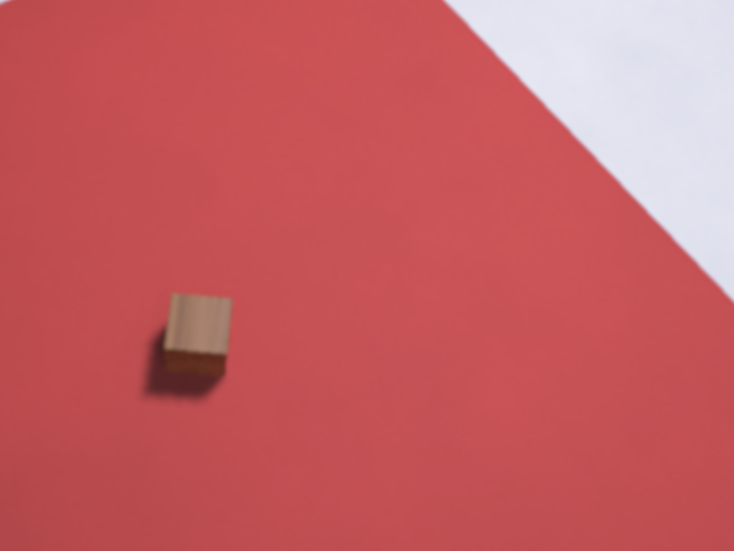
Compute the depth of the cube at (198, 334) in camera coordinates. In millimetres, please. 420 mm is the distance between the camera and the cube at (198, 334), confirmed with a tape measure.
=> 420
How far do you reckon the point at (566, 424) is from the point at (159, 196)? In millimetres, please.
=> 244
